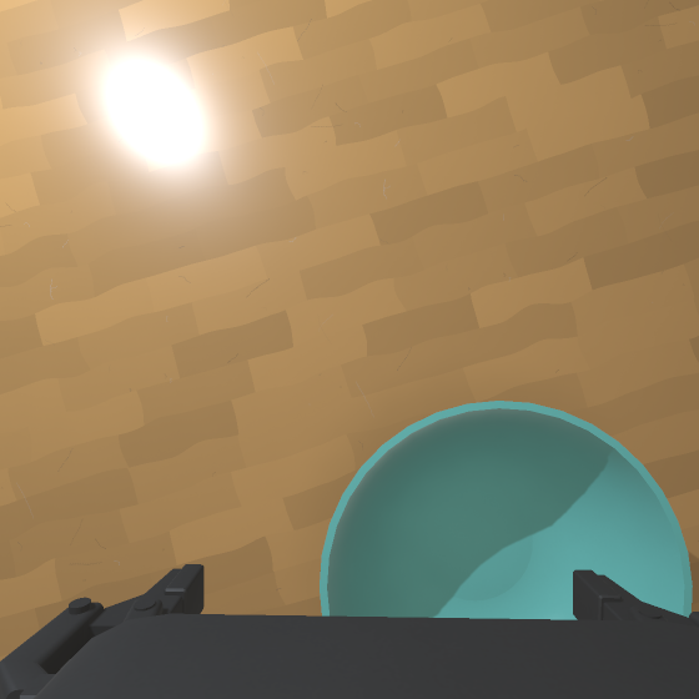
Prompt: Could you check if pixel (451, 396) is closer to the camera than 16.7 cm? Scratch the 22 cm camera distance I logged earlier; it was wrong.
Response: no

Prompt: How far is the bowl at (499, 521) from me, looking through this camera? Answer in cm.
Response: 22.5

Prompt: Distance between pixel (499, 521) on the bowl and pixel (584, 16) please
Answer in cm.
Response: 26

